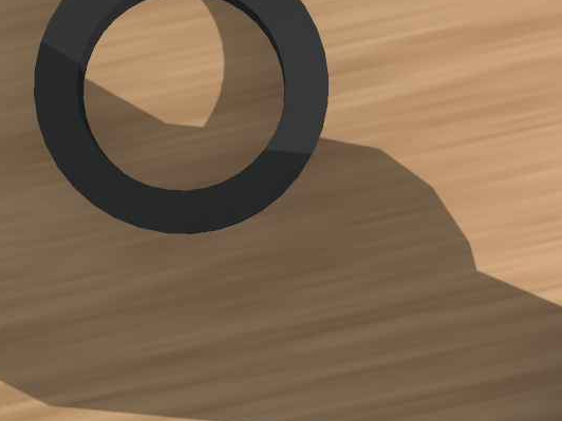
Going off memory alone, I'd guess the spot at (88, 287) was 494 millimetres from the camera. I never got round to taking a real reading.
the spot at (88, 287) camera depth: 622 millimetres
